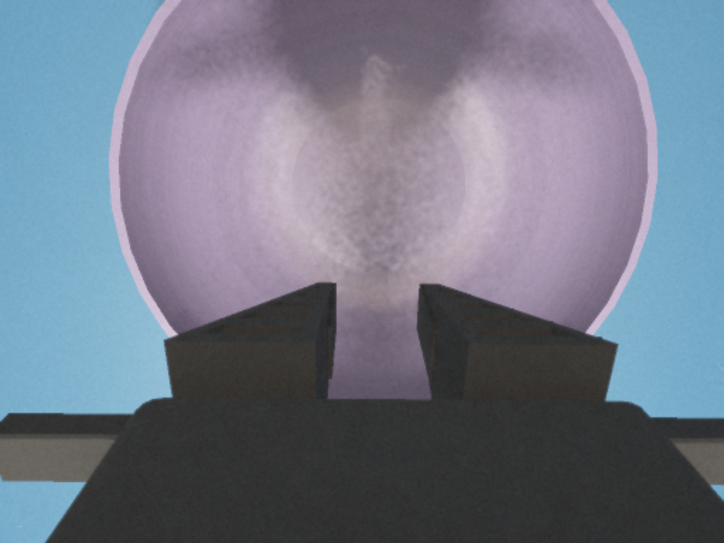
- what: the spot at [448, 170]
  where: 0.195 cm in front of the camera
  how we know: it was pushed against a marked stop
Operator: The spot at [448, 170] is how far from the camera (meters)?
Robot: It looks closer to 0.195 m, so I'd double-check that 0.195 cm.
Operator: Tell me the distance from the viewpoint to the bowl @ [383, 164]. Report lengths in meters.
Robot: 0.194 m
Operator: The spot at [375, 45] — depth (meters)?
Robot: 0.176 m
